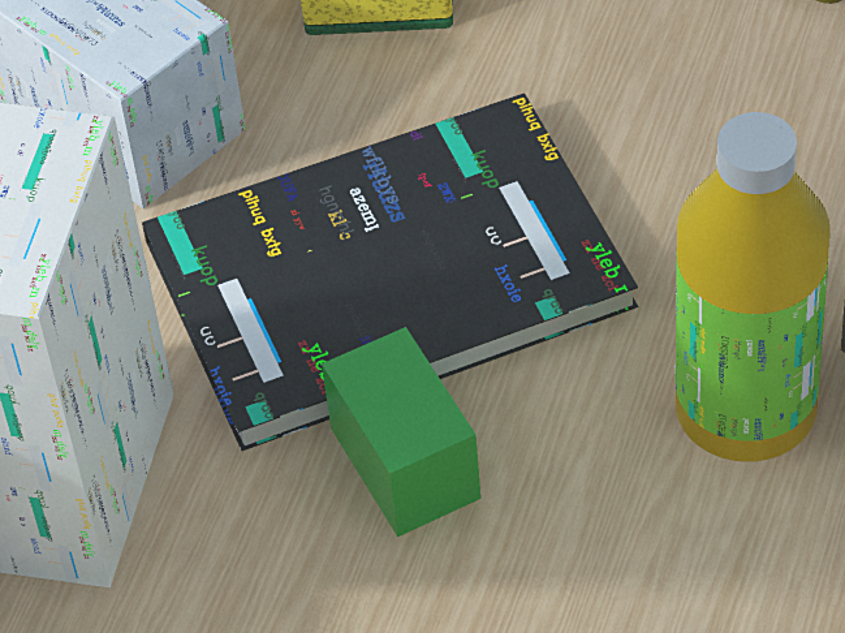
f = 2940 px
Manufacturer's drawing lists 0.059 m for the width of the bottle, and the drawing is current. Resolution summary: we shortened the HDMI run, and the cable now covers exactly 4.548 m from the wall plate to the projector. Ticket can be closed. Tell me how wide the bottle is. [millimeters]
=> 59 mm.
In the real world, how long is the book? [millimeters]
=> 184 mm.
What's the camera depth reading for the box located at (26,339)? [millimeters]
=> 1060 mm.
